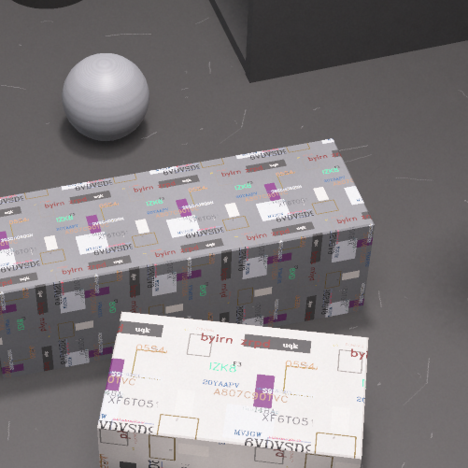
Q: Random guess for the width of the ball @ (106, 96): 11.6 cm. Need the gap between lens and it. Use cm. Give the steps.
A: Physical size ≈ 5.6 cm
Opposite edges: (62, 97), (148, 97)
Size in pixels = 148 - 62 = 86 px
Focal length ≈ 1450 px
Distance from the camera = focal length · physical size / size in pixels = 1450 · 5.6 / 86 = 94.4 cm
